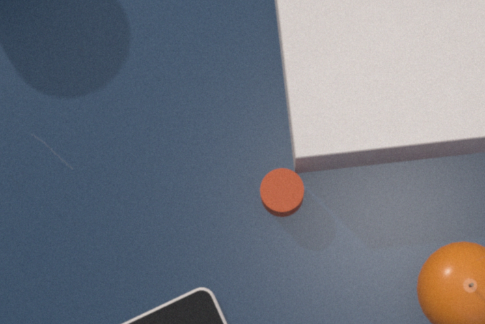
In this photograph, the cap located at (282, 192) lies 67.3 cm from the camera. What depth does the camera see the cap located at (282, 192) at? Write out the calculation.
Depth ≈ 67.3 cm, as given
So the depth is 67.3 cm.
